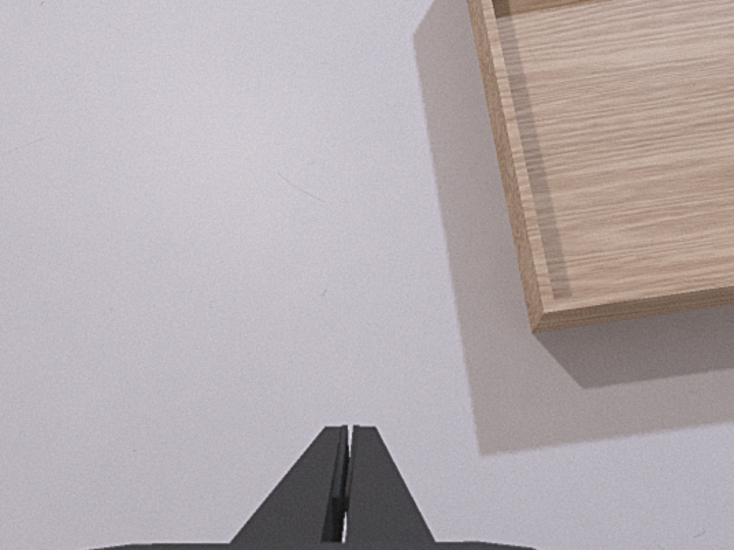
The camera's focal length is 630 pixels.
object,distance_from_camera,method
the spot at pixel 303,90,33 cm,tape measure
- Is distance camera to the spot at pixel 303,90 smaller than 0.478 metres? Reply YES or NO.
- YES
